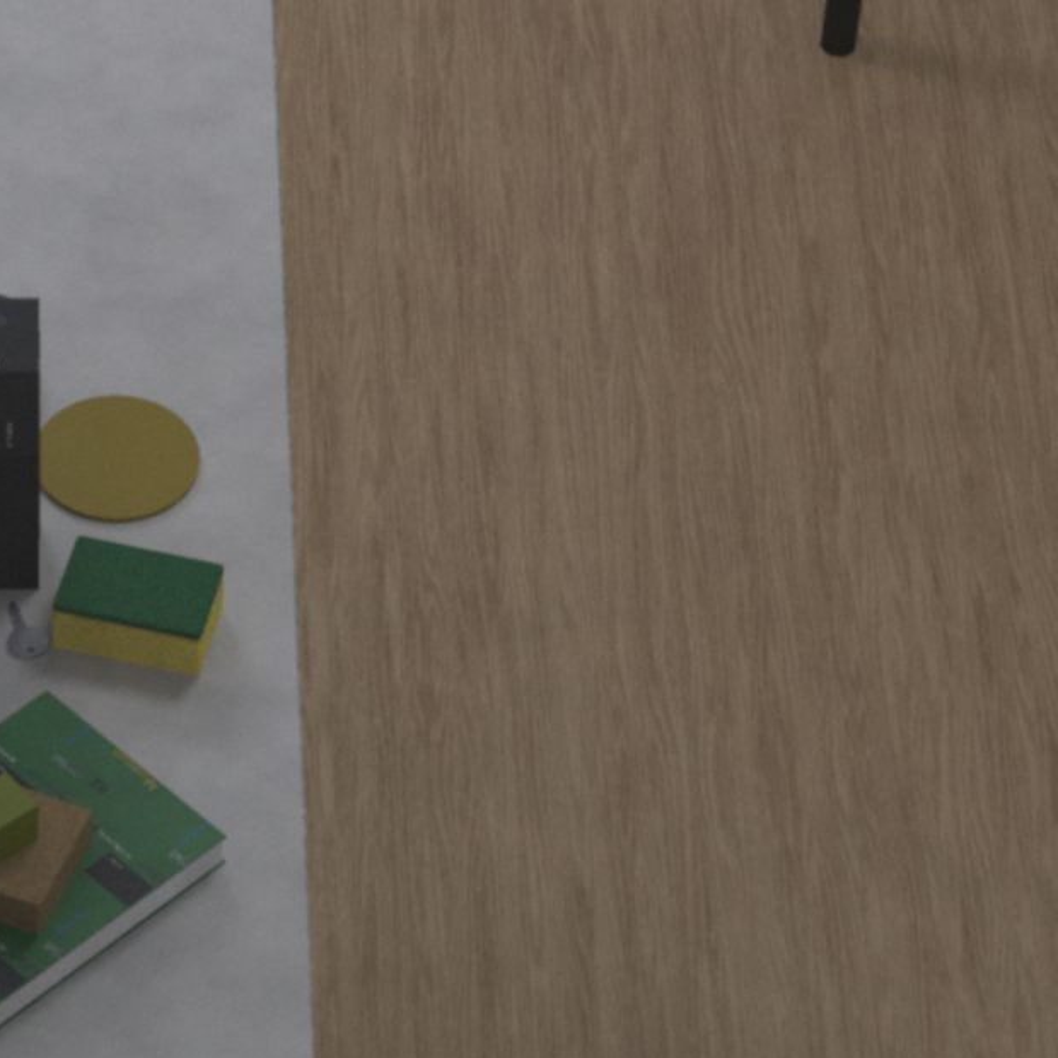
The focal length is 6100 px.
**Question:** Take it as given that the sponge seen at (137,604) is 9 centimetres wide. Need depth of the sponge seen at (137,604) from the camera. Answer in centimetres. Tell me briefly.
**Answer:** It's 340 centimetres away.

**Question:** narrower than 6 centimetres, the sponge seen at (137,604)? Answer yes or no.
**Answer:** No

